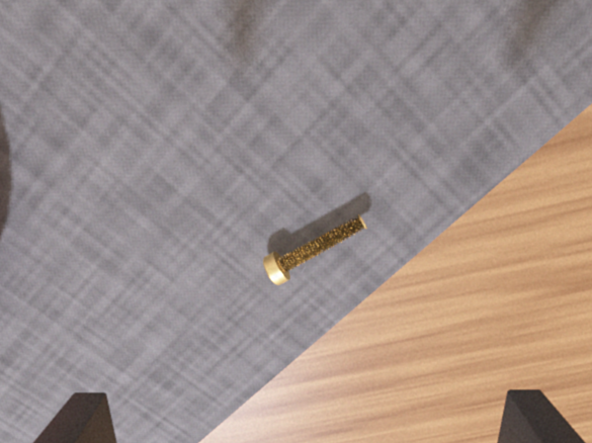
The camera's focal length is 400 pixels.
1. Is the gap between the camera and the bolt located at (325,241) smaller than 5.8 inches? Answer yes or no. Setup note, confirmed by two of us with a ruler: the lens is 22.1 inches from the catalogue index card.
no
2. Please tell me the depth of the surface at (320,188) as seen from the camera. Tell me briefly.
7.2 inches or so.
